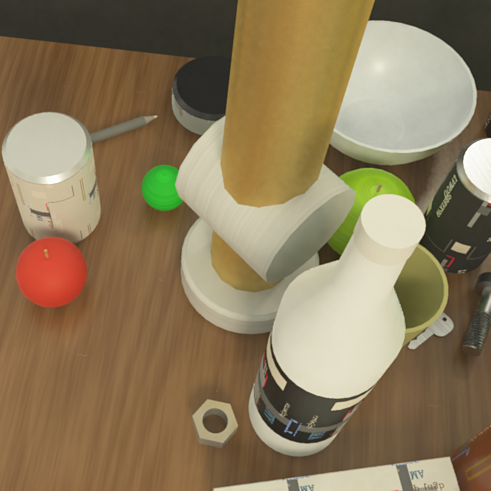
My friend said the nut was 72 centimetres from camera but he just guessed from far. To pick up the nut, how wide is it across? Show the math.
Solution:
Distance from the camera ~ 58.9 cm
Opposite edges: (192, 419), (237, 428)
Apparent size = sqrt((237 - 192)**2 + (428 - 419)**2) = 46 px
Focal length ~ 740 px
Physical size = distance from the camera * apparent size / focal length = 58.9 * 46 / 740 = 3.7 cm
